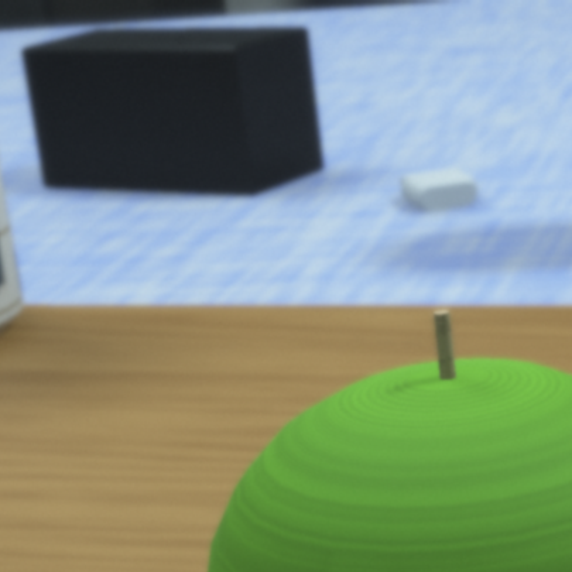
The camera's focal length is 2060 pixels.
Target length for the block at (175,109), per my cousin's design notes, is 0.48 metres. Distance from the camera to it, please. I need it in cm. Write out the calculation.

Actual span: about 12.3 cm
Endpoints: (32, 113), (317, 110)
Span in pixels = sqrt((317 - 32)^2 + (113 - 110)^2) = 285 px
Distance from the camera = focal length * actual span / span in pixels = 2060 * 12.3 / 285 = 88.9 cm
